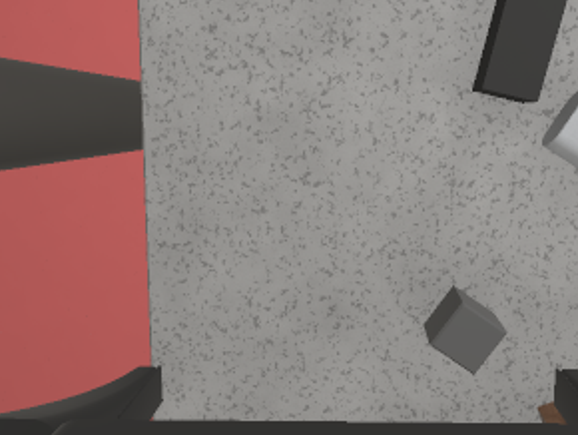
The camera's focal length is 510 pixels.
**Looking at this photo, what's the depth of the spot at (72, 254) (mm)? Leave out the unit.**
1302

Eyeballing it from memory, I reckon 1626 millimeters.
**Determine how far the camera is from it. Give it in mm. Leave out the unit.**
1302

